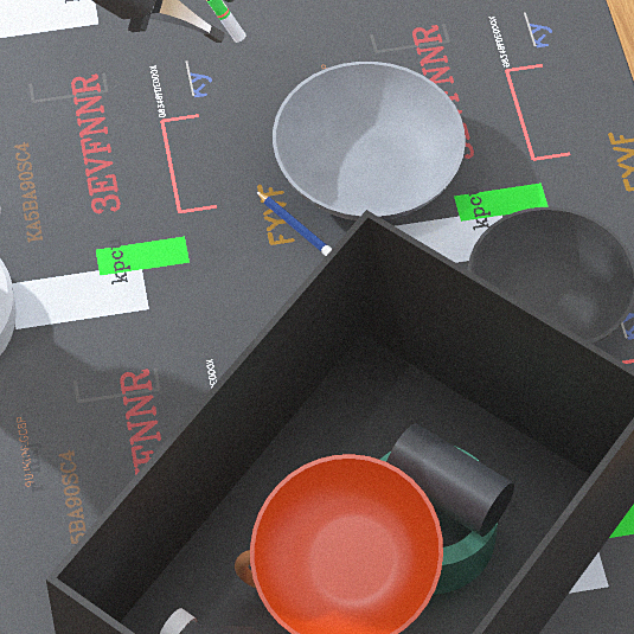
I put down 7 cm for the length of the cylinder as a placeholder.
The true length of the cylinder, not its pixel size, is 9 cm.
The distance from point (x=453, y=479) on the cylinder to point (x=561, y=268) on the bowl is 28 cm.
